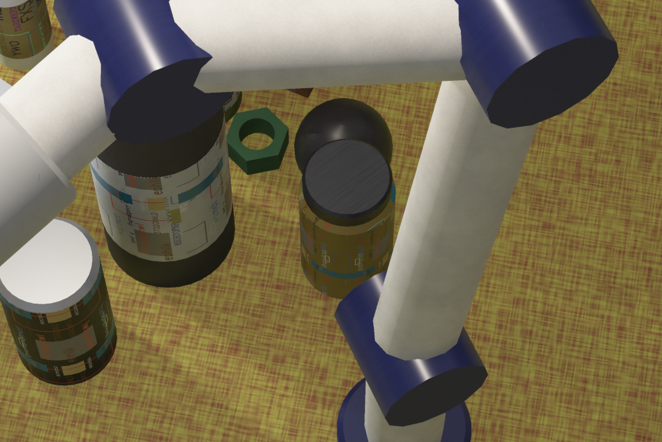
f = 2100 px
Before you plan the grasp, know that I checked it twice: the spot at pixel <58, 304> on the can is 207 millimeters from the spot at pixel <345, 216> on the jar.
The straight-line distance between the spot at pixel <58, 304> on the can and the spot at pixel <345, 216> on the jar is 207 millimeters.
